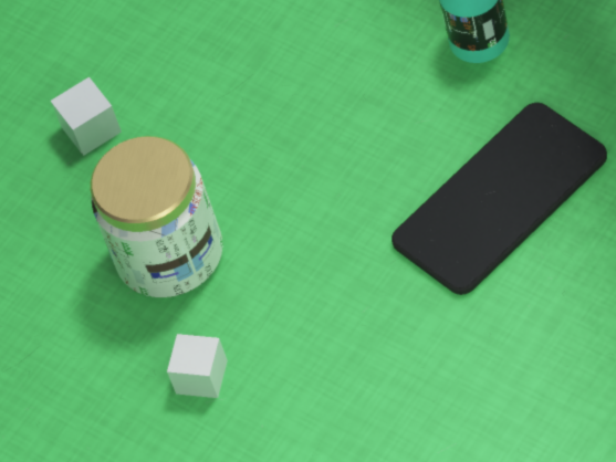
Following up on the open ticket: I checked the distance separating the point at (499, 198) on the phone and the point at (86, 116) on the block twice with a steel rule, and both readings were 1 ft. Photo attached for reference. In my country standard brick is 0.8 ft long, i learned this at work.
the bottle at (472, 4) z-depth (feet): 7.2
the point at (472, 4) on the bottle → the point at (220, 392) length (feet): 1.1
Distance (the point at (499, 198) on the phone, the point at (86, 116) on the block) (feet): 1
